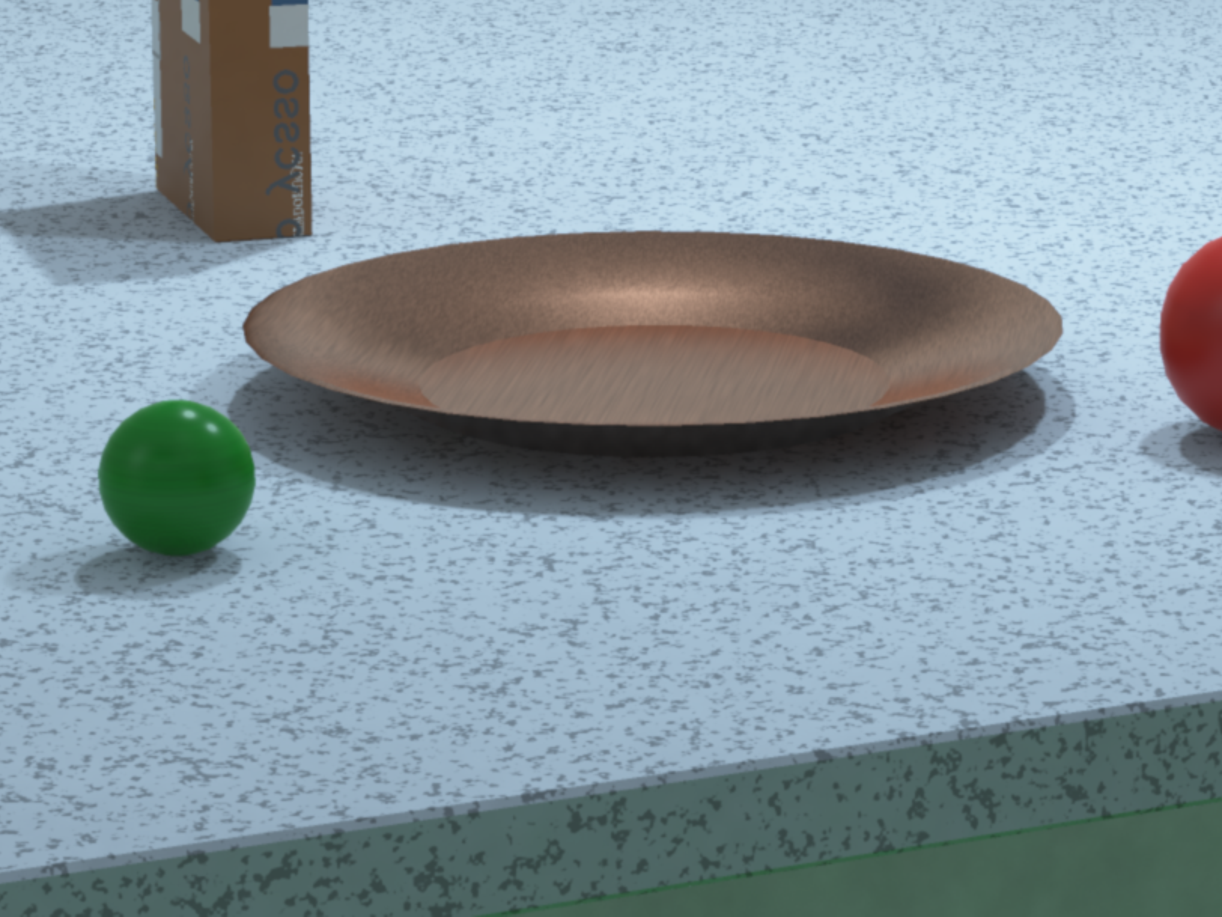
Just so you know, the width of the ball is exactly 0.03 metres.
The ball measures 0.03 metres across.
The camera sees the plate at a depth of 1.21 metres.
